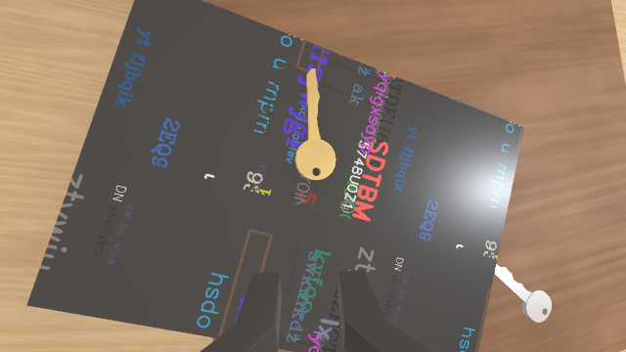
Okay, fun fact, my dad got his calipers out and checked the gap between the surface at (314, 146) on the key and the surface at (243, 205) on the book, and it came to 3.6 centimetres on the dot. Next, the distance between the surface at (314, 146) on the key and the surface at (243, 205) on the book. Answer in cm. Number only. 3.6
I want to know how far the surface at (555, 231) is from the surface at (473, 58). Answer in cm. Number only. 10.4
